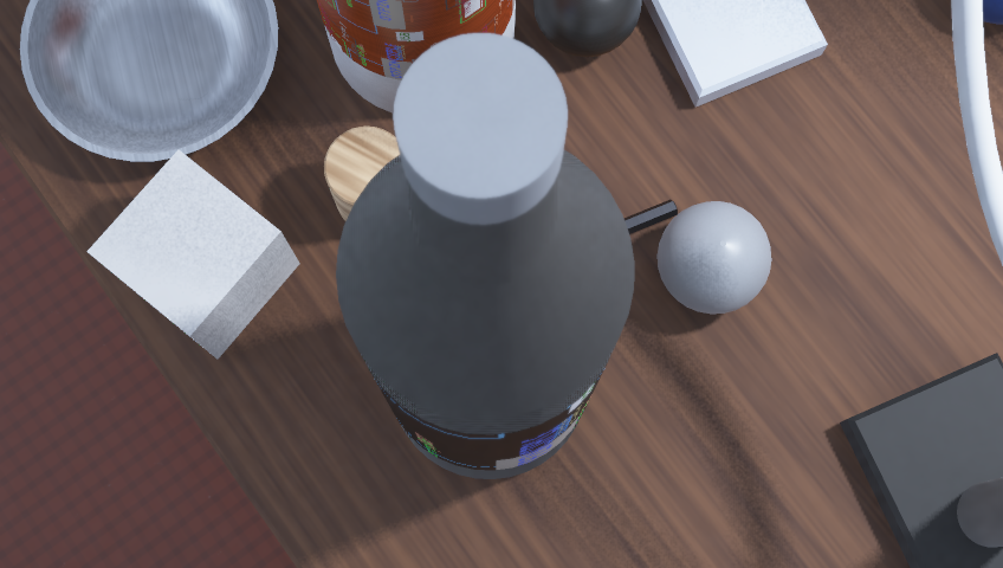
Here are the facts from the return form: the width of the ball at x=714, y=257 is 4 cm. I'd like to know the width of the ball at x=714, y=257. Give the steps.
Physical size = 4.0 cm (your figure)
So the width is 4.0 cm.
